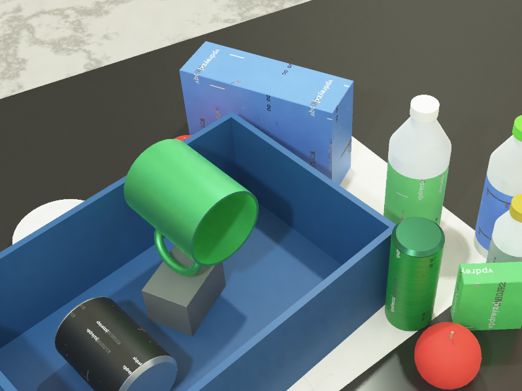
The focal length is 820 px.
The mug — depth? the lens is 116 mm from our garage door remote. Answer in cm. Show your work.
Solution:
True size ≈ 13.8 cm
Edges: (129, 169), (236, 250)
Size in pixels = √((236 − 129)² + (250 − 169)²) = 134 px
Depth = focal length × true size ÷ size in pixels = 820 × 13.8 ÷ 134 = 84.4 cm
